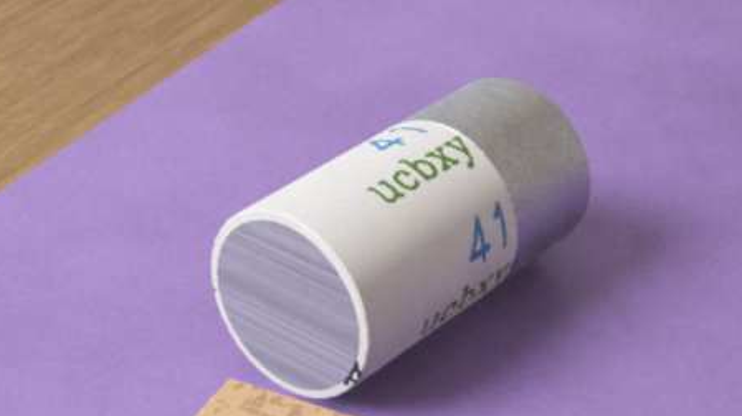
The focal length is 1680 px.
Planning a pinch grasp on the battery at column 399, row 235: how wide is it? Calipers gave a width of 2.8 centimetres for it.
2.8 centimetres

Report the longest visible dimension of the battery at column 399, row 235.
6.2 centimetres

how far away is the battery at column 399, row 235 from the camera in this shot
23 centimetres

